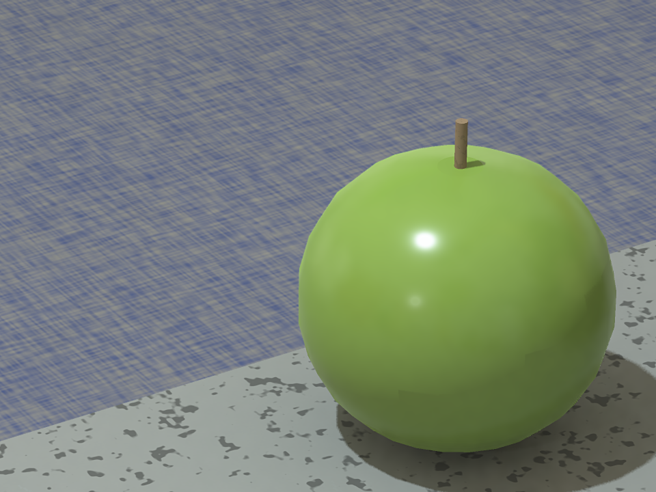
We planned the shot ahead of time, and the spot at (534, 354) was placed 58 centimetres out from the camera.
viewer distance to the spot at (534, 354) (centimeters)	58
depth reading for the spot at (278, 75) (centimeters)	217
